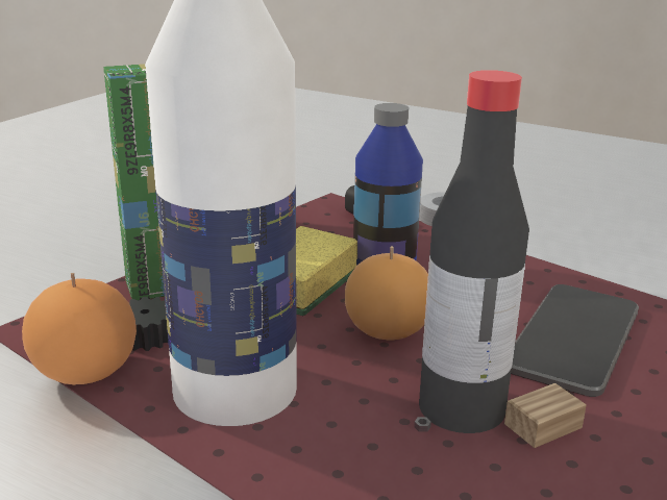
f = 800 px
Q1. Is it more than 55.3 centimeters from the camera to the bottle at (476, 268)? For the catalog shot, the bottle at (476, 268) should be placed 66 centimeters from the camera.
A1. No.

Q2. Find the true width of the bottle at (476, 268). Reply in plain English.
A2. 5.8 centimeters wide.

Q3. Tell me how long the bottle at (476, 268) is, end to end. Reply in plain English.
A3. close to 23.5 centimeters

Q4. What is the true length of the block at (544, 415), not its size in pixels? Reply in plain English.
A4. I'd put the block at (544, 415) at 4.9 centimeters.

